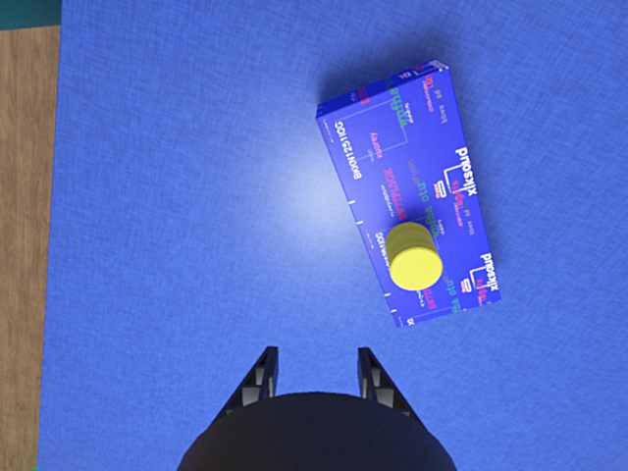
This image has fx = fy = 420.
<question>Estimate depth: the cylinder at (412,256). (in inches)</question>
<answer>12.7 inches</answer>
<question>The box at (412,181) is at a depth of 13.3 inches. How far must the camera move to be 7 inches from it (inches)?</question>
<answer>6.3 inches</answer>
